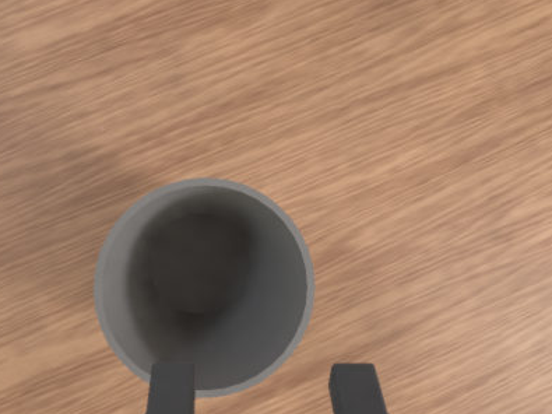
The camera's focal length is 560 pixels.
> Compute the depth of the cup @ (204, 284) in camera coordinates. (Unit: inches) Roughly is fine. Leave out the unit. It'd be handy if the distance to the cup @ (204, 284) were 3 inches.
12
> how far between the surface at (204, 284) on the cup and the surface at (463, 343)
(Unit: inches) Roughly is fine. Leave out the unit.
6
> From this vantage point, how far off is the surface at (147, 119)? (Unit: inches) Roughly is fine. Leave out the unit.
11
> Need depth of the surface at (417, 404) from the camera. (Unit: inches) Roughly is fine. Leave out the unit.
12
